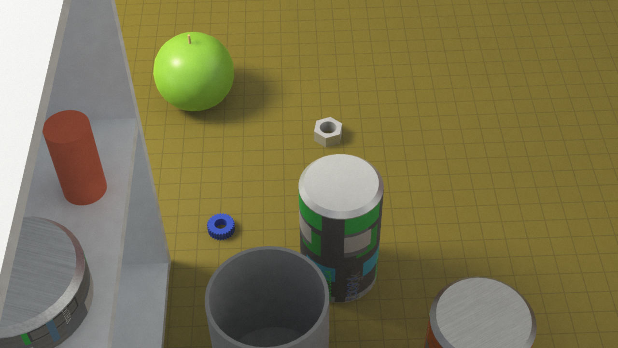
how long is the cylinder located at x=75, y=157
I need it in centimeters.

~6.5 cm.

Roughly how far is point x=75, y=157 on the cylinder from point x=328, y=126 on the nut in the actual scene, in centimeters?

~37.3 cm.

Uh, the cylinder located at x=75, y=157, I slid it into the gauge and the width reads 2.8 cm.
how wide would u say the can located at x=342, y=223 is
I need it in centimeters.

~6.3 cm.

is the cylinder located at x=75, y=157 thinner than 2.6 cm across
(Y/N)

N.

